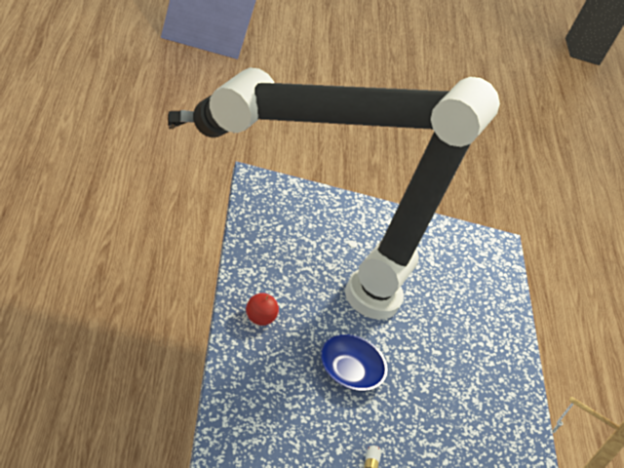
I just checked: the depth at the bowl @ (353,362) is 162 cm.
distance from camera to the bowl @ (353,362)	162 cm
